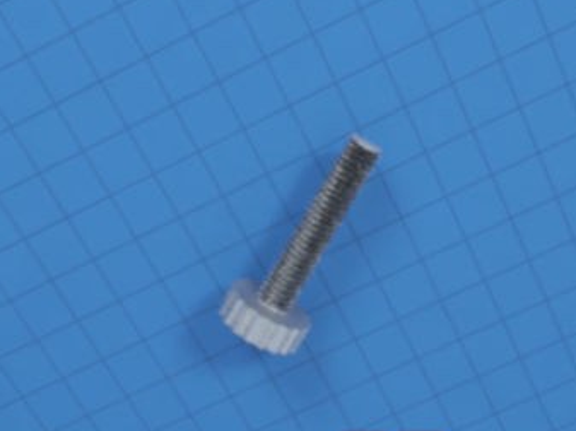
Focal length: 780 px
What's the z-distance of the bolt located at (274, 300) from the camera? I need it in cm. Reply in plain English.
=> Looks like 24.4 centimetres.
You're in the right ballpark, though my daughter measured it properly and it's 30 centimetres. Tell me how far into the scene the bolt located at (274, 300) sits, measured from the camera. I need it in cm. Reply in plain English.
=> The camera is 30 centimetres from the bolt located at (274, 300).
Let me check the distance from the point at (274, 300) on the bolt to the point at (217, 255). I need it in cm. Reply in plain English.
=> I get 3.5 centimetres.
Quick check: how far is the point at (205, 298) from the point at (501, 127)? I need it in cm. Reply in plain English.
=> Straight line: 13.8 centimetres.
